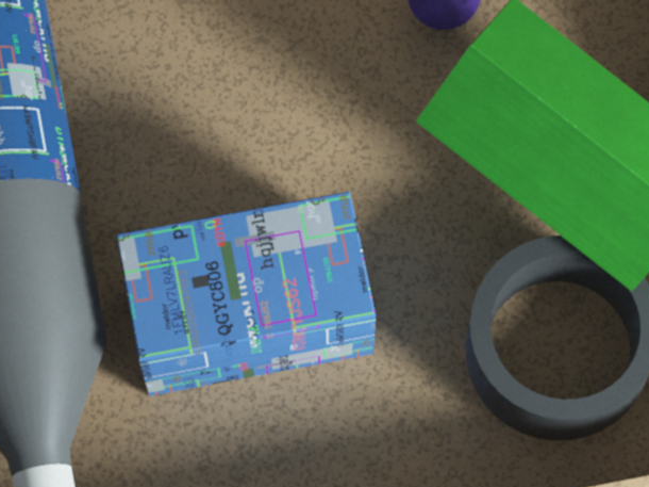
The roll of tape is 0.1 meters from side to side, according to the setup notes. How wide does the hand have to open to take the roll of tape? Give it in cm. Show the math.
Real size = 10.0 cm (as stated)
So the width is 10.0 cm.
